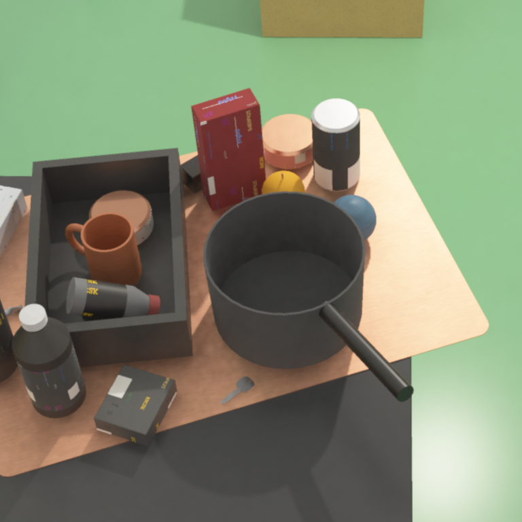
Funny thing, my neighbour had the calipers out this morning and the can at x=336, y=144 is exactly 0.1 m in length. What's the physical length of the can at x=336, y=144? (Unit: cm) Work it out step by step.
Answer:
Real span = 10.0 cm (given)
There's nothing to calculate: the length is 10.0 cm.
